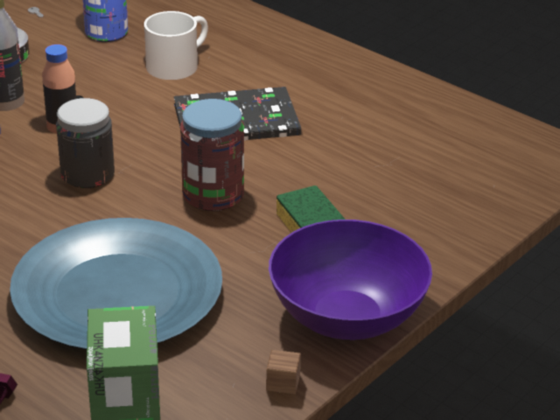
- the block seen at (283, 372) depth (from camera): 1.6 m.
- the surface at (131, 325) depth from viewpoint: 1.4 m.
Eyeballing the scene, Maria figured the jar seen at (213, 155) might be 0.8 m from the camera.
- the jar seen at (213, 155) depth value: 1.8 m.
